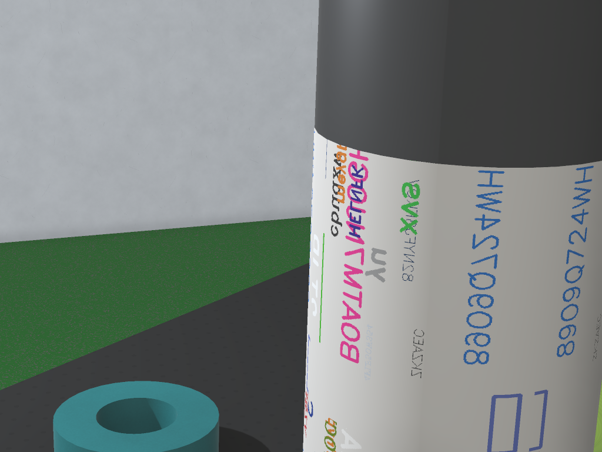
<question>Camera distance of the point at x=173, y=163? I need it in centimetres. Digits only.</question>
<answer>296.4</answer>
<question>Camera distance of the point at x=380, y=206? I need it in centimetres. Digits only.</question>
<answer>28.7</answer>
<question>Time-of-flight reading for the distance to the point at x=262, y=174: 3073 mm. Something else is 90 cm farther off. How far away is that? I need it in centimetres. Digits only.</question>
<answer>397.3</answer>
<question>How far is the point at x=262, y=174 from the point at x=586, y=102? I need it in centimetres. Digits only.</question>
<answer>280.5</answer>
